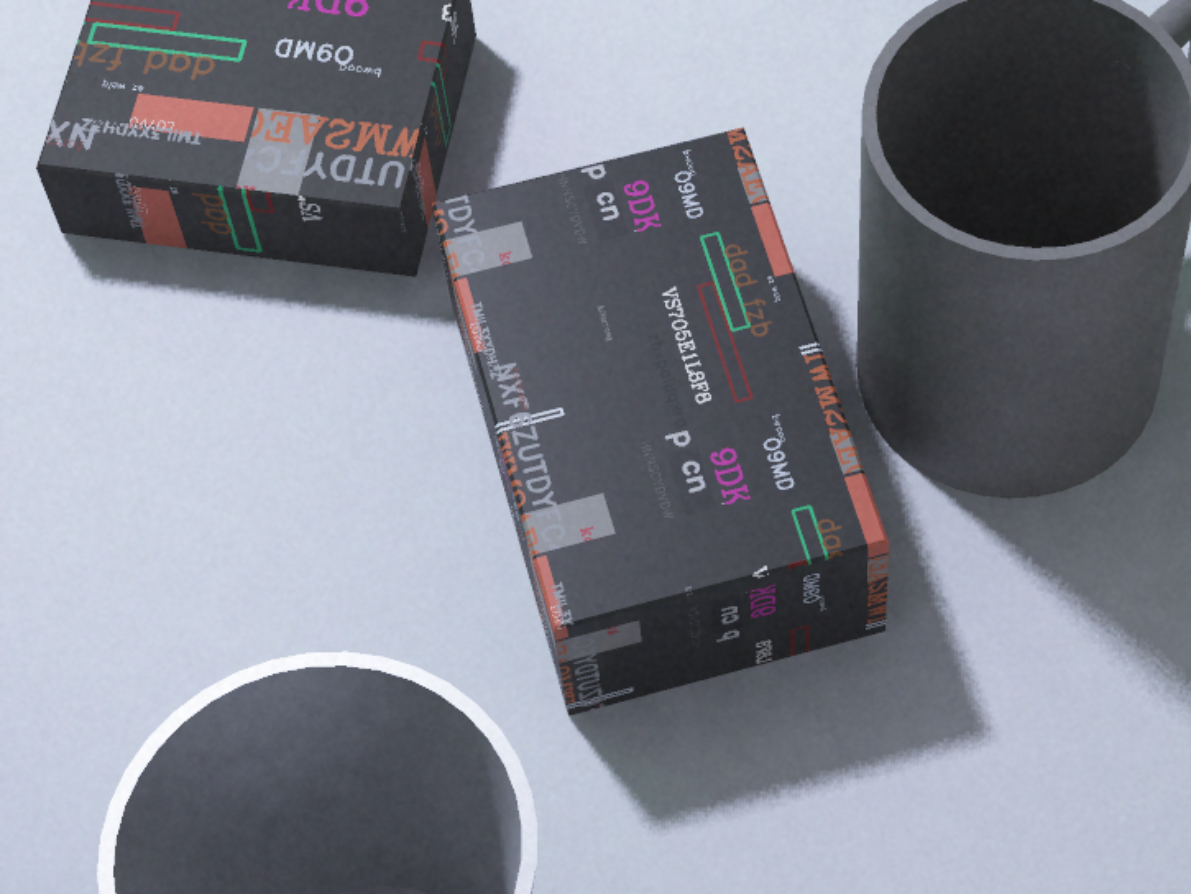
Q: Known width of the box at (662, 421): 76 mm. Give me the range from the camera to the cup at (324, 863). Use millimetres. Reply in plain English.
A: Relative to the camera, the cup at (324, 863) sits at a depth of 648 mm.
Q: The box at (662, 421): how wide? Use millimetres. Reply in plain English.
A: Measured across, the box at (662, 421) comes to 76 mm.
